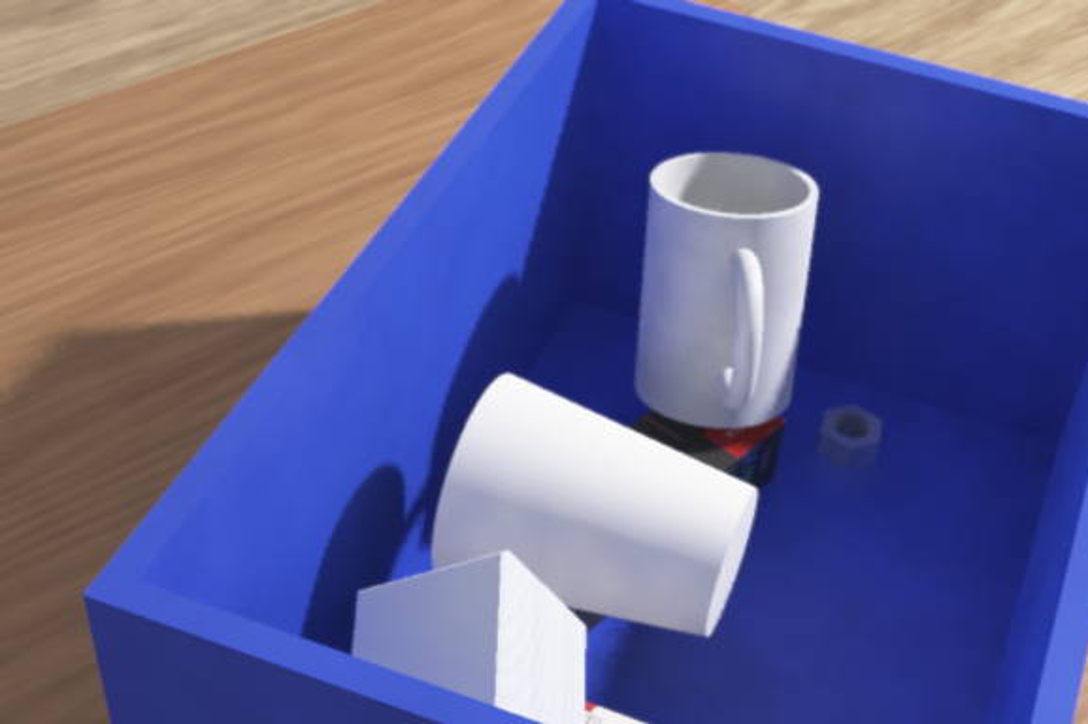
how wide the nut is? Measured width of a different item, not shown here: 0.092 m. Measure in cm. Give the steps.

Depth ≈ 75.1 cm
Endpoints: (820, 433), (880, 441)
Span in pixels = sqrt((880 - 820)^2 + (441 - 433)^2) = 61 px
Focal length ≈ 1690 px
Real span = depth * span in pixels / focal length = 75.1 * 61 / 1690 = 2.7 cm
